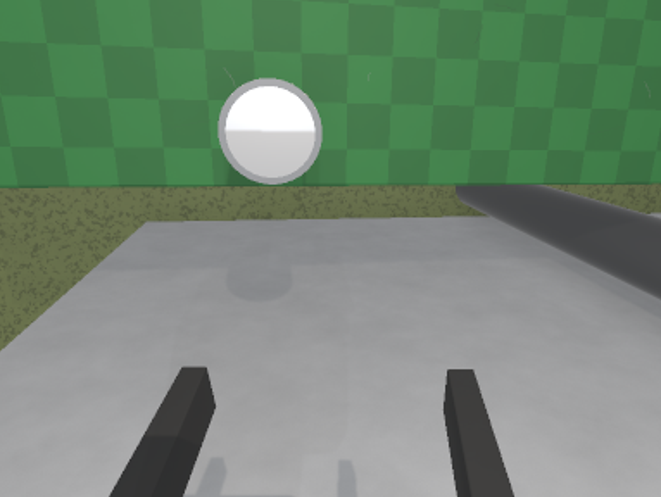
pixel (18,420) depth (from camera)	38.2 centimetres
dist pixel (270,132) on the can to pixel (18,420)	31.5 centimetres
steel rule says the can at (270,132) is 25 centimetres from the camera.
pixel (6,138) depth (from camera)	36.2 centimetres
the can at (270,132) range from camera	25 centimetres
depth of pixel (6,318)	107.9 centimetres
